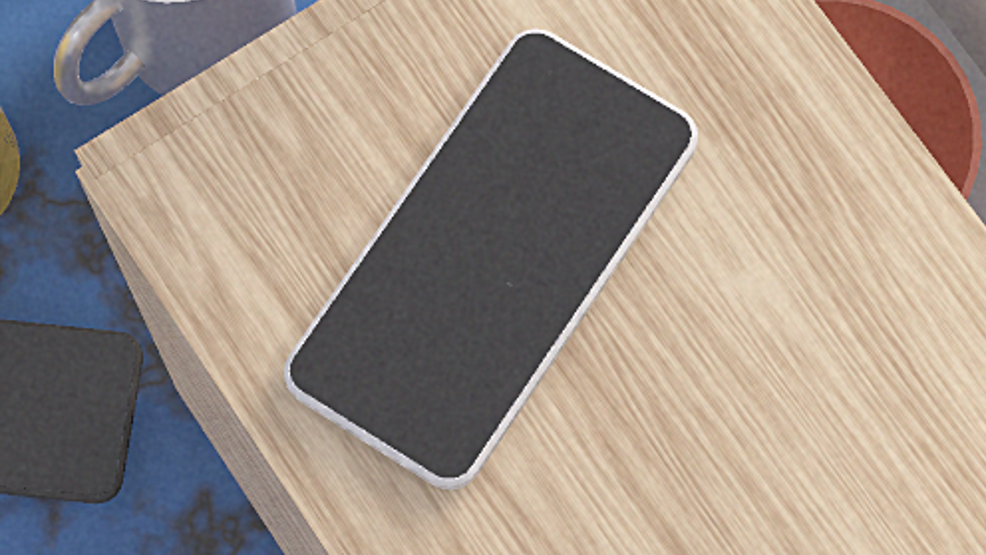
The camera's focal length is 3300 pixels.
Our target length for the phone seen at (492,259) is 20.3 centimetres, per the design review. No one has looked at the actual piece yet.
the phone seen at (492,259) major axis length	15.1 centimetres.
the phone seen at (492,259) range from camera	108.6 centimetres.
